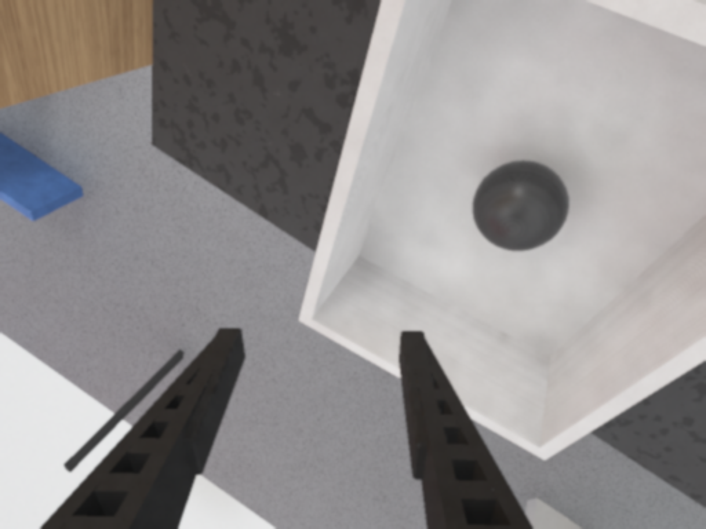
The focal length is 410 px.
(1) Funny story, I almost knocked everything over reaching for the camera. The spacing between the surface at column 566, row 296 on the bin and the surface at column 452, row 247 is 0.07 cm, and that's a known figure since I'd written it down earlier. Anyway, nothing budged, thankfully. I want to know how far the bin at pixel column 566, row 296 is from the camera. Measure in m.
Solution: Around 0.237 meters
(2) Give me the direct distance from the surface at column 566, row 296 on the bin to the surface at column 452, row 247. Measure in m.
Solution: Roughly 0.07 meters. The 0.07 cm figure must have the wrong number or unit.
